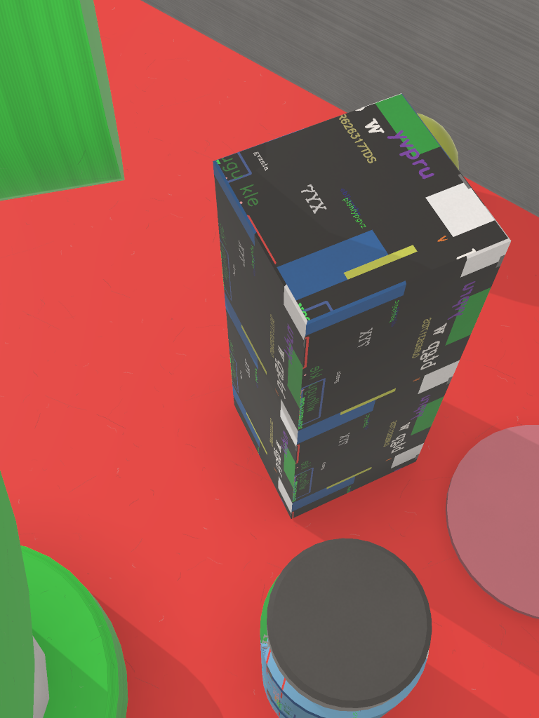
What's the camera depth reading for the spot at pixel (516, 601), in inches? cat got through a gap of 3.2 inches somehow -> 16.1 inches
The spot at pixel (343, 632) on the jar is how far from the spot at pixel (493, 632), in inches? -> 6.2 inches
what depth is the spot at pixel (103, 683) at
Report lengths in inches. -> 14.2 inches
